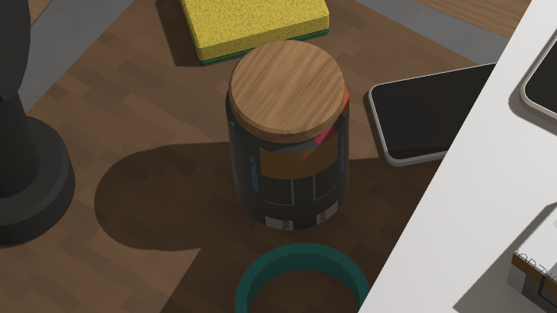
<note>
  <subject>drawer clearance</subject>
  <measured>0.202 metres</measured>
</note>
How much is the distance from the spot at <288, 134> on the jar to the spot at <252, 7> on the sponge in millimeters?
209mm.

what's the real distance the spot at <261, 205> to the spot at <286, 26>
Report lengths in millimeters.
164mm.

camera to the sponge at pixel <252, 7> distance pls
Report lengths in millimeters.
1053mm.

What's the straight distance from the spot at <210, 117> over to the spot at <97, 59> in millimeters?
106mm.

